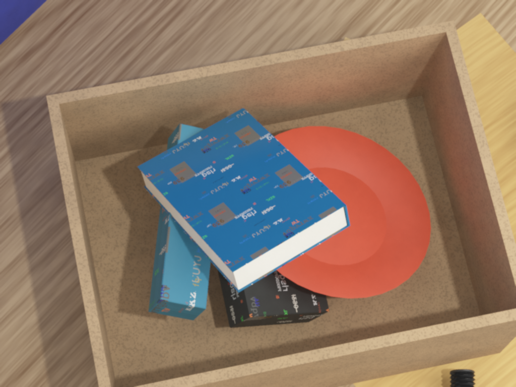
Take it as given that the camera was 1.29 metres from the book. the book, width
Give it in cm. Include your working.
Distance ≈ 129.0 cm (given)
Edge pixels: (193, 241), (291, 153)
Apparent span = √((291 − 193)² + (241 − 153)²) = 132 px
Focal length ≈ 1430 px
True span = distance × apparent span / focal length = 129.0 × 132 / 1430 = 11.9 cm
